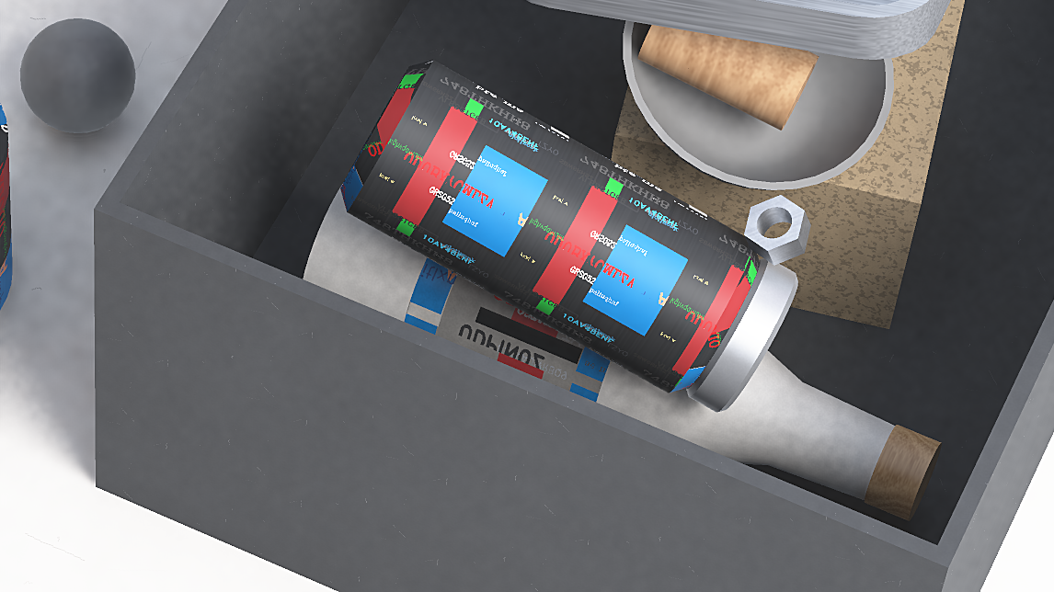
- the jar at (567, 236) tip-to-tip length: 0.5 ft.
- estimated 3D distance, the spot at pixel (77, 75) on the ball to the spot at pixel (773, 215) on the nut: 0.9 ft.
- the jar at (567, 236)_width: 0.2 ft.
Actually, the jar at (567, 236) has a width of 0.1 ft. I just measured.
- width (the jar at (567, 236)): 0.1 ft.
